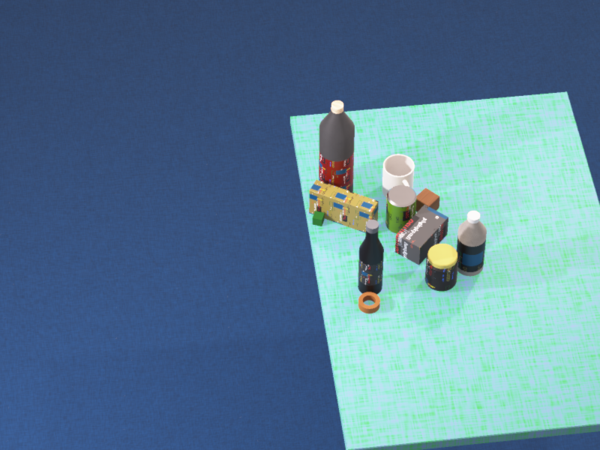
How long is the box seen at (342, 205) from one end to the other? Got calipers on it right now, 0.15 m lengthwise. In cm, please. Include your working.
Physical span ~ 15.0 cm, as given
So the length is 15.0 cm.
